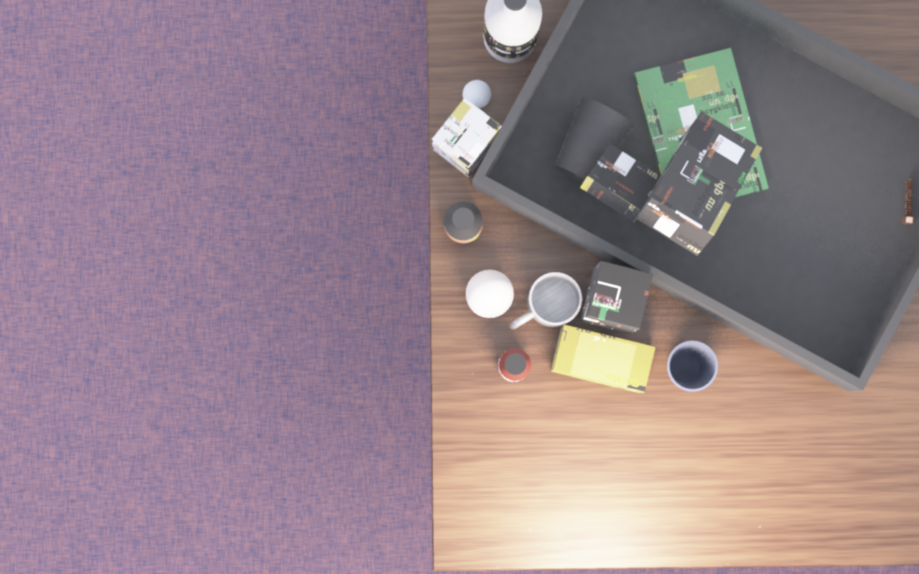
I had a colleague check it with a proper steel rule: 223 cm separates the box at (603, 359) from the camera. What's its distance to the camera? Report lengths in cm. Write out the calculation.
Distance = 223.0 cm (from the question)
There's nothing to calculate: the depth is 223.0 cm.
